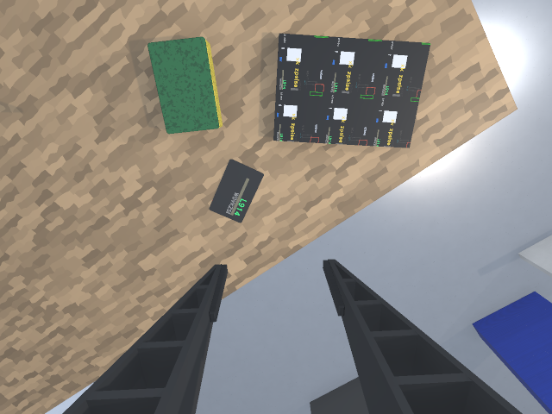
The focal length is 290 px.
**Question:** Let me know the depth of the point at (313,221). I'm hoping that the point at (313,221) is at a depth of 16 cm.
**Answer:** The camera is 45 cm from the point at (313,221).

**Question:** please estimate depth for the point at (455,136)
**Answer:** About 41.1 cm from the camera.

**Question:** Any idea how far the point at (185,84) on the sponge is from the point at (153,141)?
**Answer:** It's about 9.9 cm.

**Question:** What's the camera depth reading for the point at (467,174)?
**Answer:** I'd estimate 120.1 cm.

